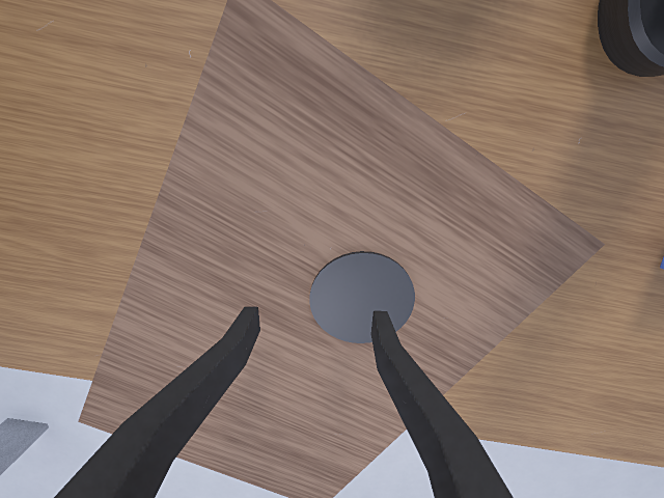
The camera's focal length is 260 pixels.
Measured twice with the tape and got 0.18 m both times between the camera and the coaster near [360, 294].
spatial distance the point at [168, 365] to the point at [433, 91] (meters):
0.265
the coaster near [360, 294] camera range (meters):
0.18
